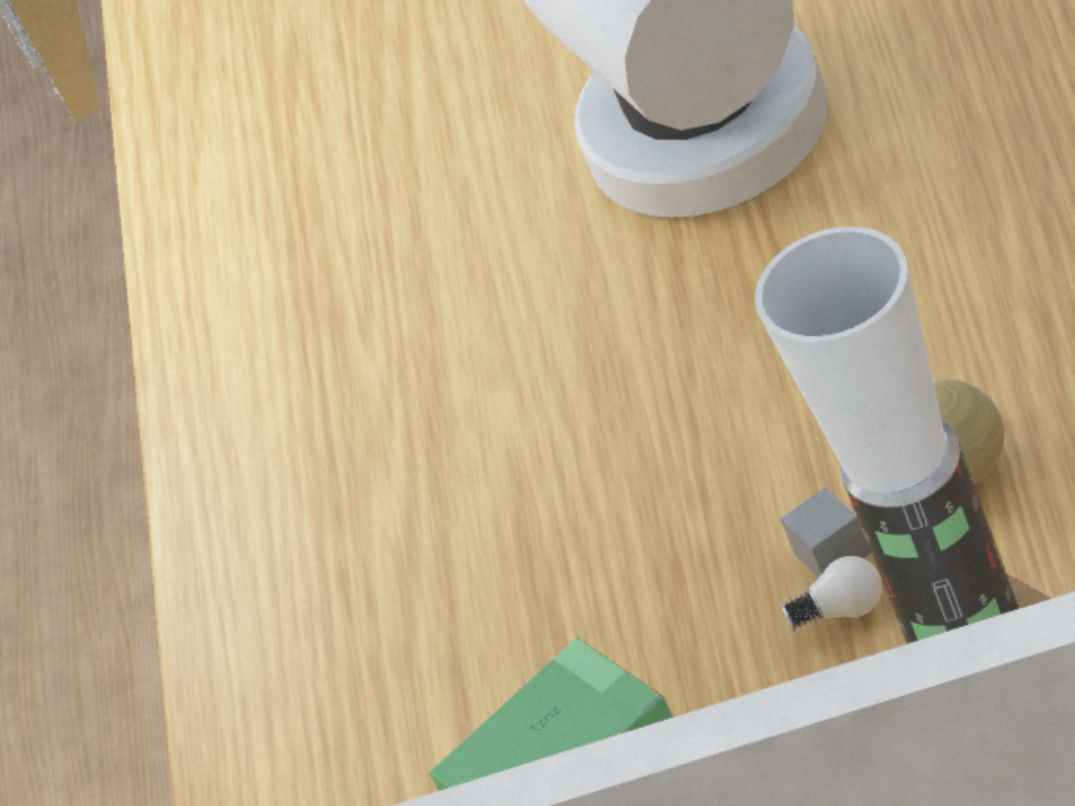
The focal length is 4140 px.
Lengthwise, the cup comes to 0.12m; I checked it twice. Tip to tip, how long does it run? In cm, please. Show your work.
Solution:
Actual size ≈ 12.0 cm (as stated)
There's nothing to calculate: the length is 12.0 cm.
